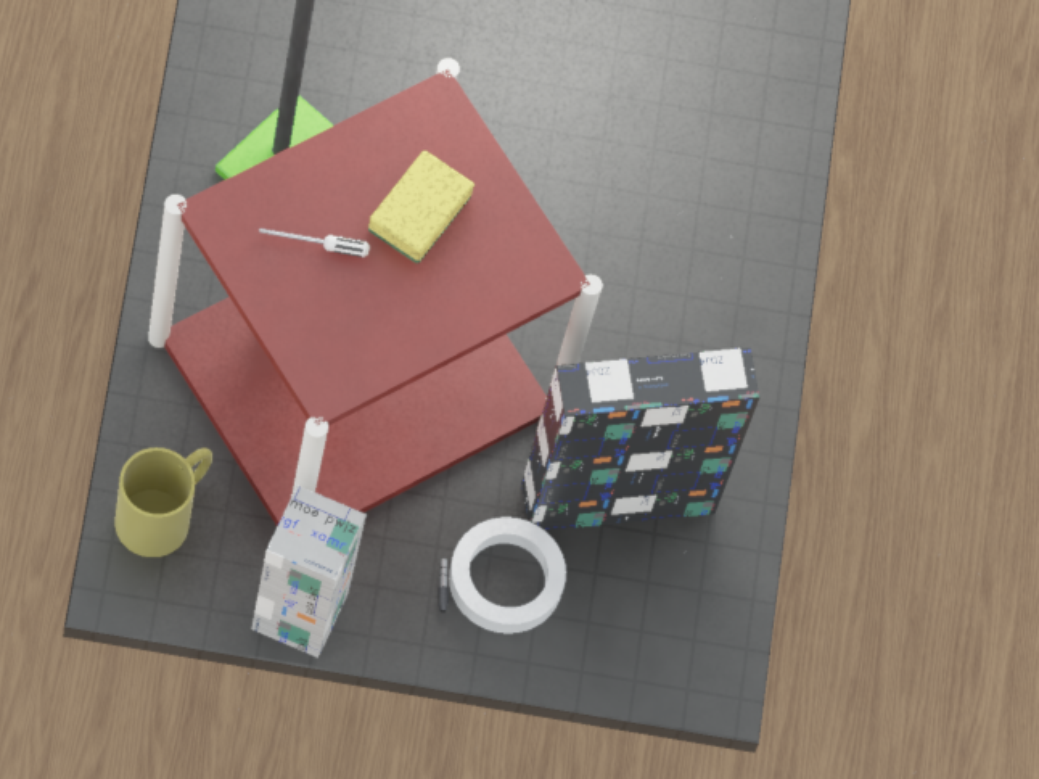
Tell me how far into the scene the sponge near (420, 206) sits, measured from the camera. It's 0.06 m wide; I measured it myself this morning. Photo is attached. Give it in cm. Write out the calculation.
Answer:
Physical size ≈ 6.0 cm (your figure)
Edges: (394, 186), (446, 227)
Apparent size = √((446 − 394)² + (227 − 186)²) = 66 px
Focal length ≈ 5400 px
Distance from the camera = focal length × physical size / apparent size = 5400 × 6.0 / 66 = 490.9 cm
